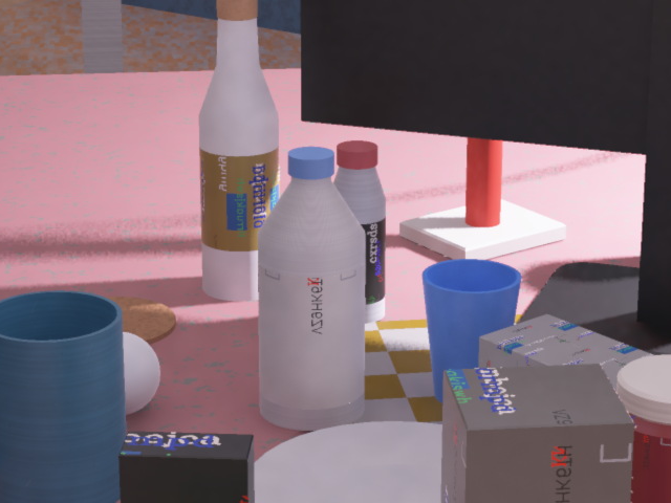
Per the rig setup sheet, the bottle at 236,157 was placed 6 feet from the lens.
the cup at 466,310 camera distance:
5 feet
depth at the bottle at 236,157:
6 feet
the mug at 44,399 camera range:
5 feet
